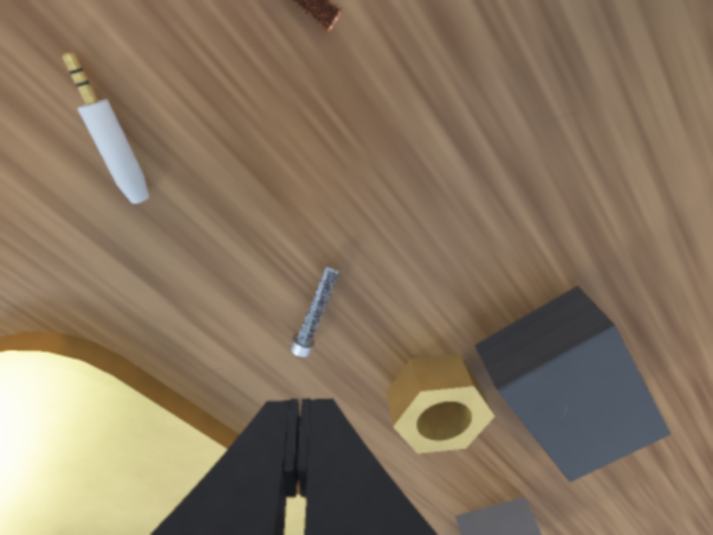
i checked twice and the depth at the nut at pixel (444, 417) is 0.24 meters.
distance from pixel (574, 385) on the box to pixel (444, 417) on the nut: 0.07 meters
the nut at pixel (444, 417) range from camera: 0.24 meters
